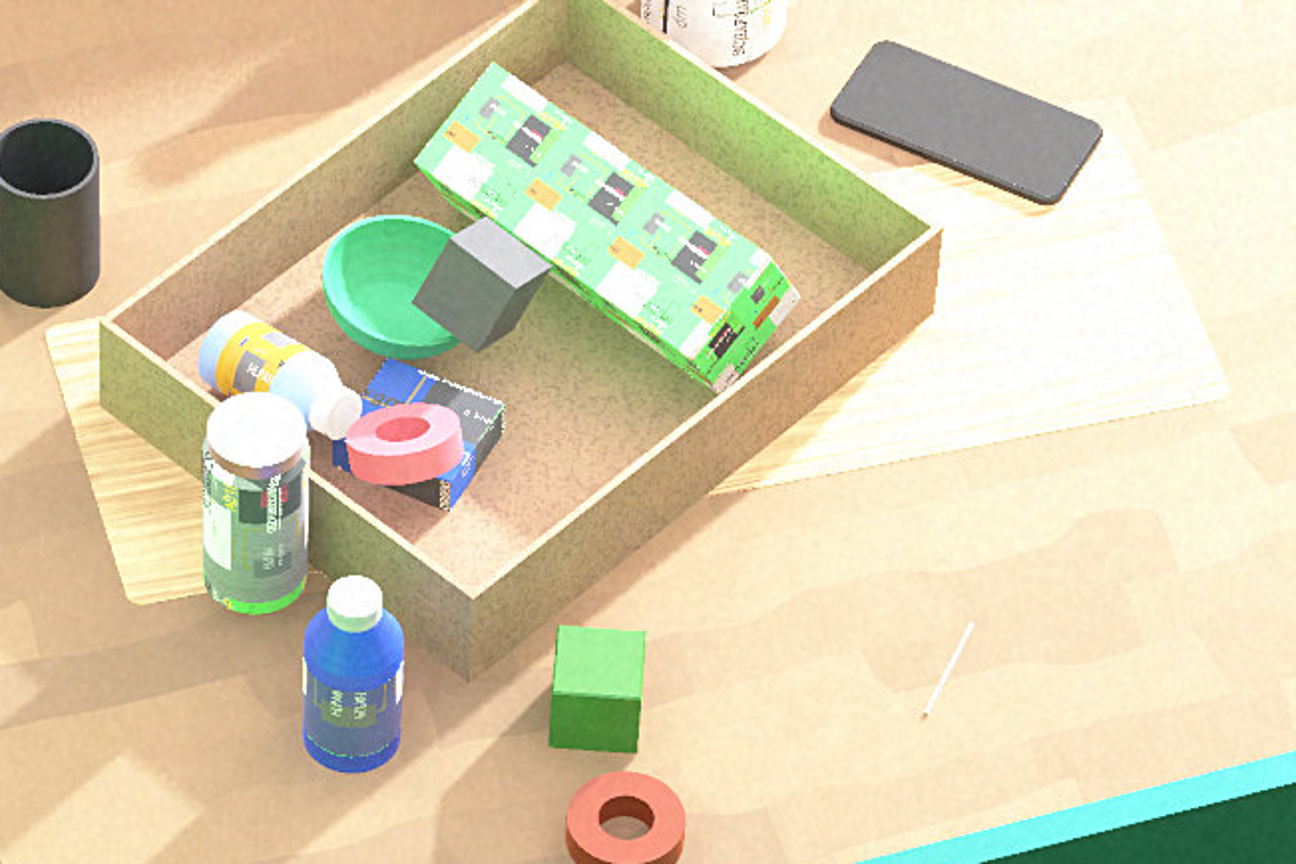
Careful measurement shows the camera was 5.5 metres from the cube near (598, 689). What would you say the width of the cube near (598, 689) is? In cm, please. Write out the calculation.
Depth ~ 550.0 cm (your figure)
Endpoints: (552, 686), (641, 692)
Size in the image = sqrt((641 - 552)**2 + (692 - 686)**2) = 89 px
Focal length ~ 7710 px
True size = depth * size in the image / focal length = 550.0 * 89 / 7710 = 6.3 cm
